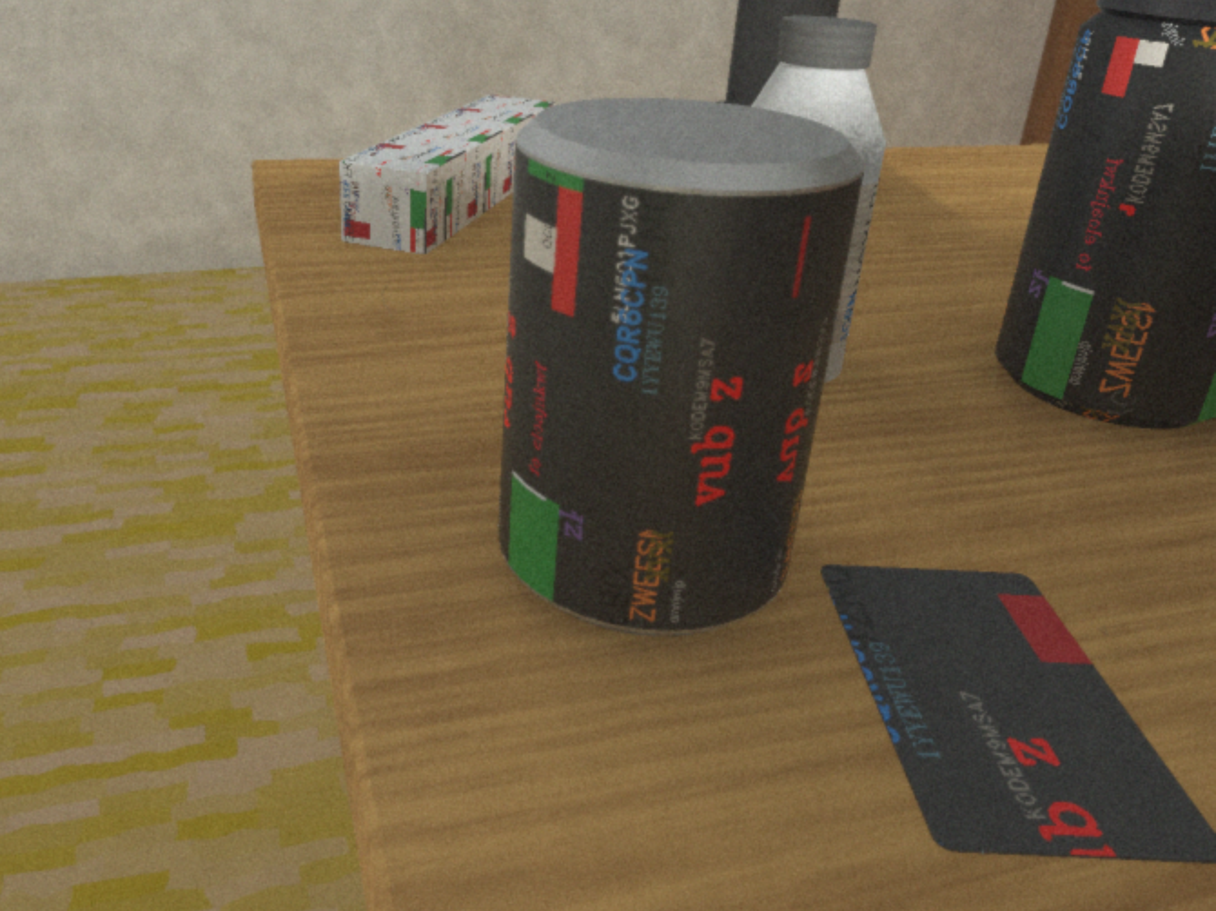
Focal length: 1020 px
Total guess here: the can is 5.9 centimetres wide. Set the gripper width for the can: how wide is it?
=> 6.9 centimetres
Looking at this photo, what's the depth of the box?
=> 46.1 centimetres
